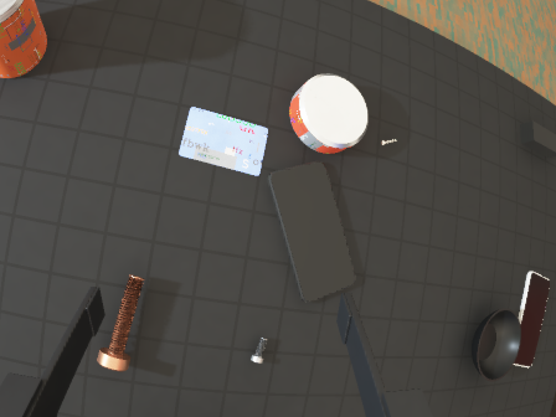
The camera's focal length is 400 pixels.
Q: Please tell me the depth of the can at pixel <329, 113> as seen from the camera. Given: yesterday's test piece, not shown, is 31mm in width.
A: 413mm
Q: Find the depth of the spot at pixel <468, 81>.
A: 551mm
